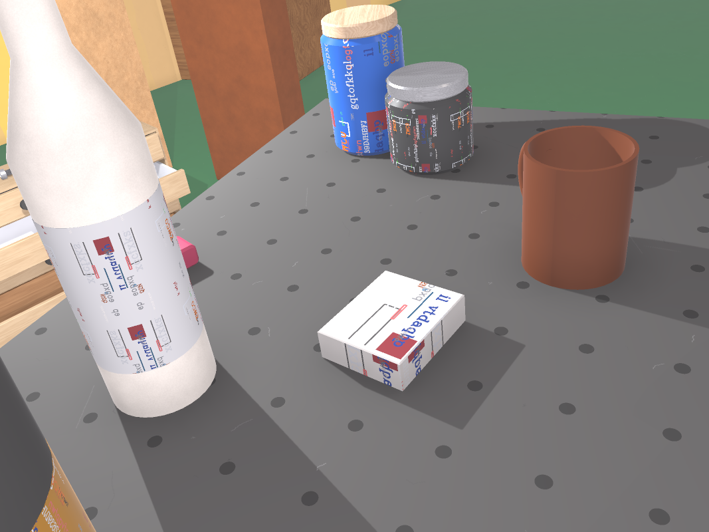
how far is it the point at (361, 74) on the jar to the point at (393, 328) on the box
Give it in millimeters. 343 millimetres.
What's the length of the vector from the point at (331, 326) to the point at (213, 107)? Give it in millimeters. 1949 millimetres.
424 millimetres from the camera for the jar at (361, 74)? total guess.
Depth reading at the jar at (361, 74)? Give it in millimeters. 702 millimetres.
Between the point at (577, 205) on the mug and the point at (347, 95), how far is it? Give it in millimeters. 327 millimetres.
